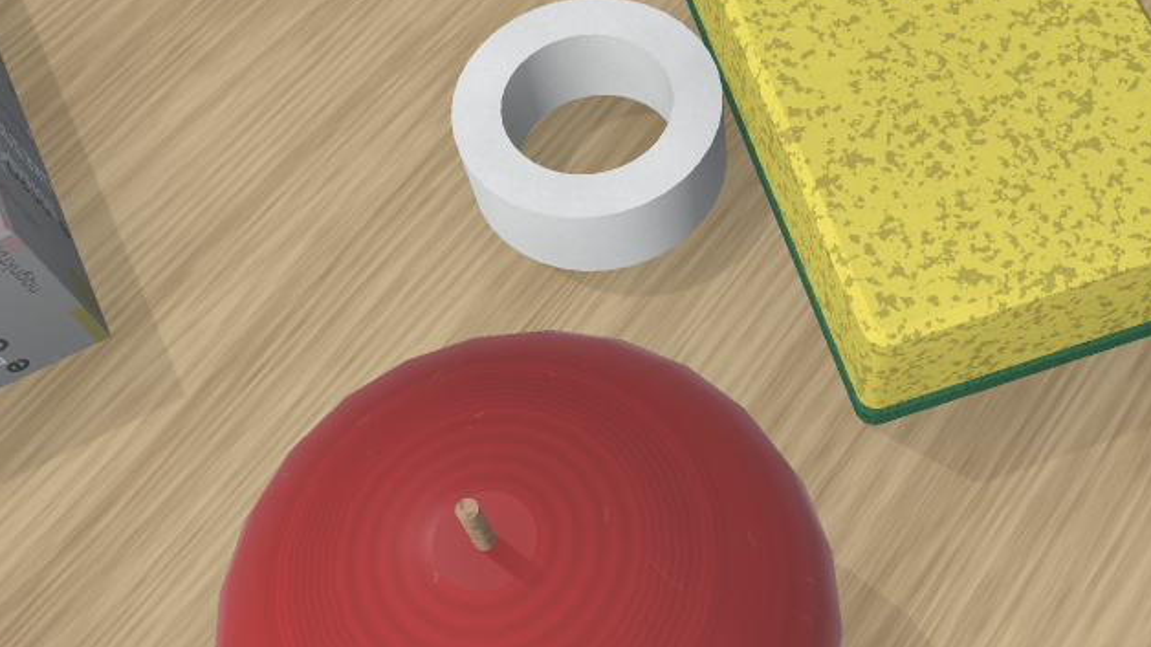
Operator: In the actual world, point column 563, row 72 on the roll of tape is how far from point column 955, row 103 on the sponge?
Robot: 8.1 cm
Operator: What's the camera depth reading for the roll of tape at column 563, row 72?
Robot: 27.7 cm
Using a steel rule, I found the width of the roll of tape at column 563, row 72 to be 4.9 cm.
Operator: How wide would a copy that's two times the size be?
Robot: 9.8 cm
